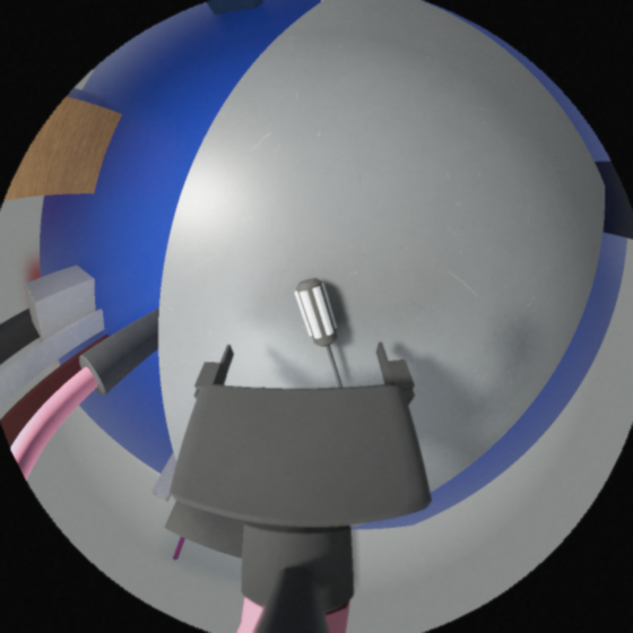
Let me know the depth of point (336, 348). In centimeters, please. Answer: 17 centimeters
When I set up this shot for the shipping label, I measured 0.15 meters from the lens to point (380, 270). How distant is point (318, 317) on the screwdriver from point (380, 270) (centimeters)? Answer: 5.9 centimeters
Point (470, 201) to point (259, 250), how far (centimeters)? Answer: 18.2 centimeters
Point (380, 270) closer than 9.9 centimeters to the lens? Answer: no
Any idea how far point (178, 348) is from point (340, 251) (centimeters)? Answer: 19.2 centimeters
